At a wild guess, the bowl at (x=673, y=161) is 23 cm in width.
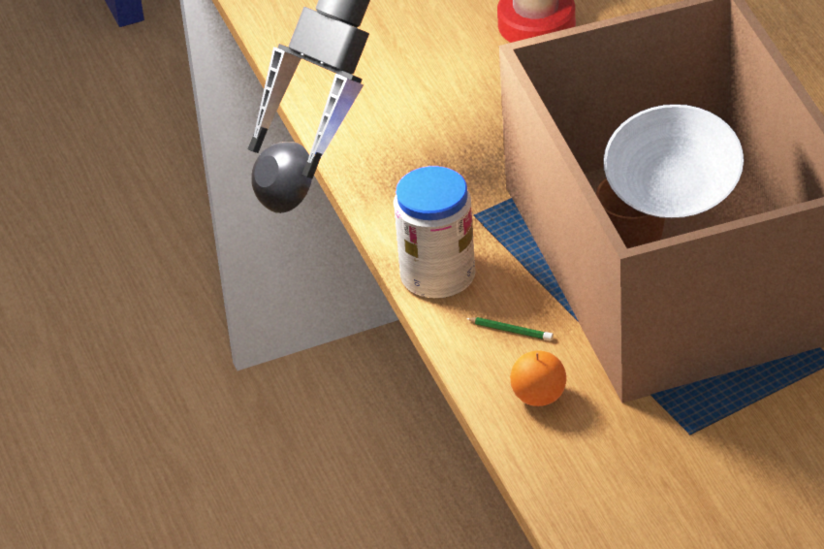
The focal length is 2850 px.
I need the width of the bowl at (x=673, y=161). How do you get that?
Depth ≈ 325.3 cm
Opposite edges: (604, 161), (743, 161)
Apparent size = 743 − 604 = 139 px
True size = depth × apparent size / focal length = 325.3 × 139 / 2850 = 15.9 cm
